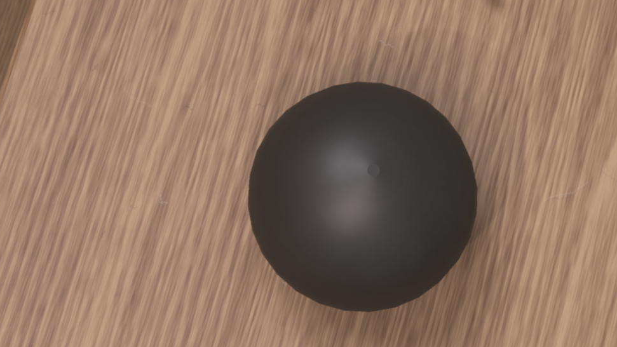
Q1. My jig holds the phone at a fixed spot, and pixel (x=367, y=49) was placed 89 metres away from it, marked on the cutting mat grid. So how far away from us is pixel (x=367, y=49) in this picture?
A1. It looks closer to 0.515 metres, so I'd double-check that 89 metres.

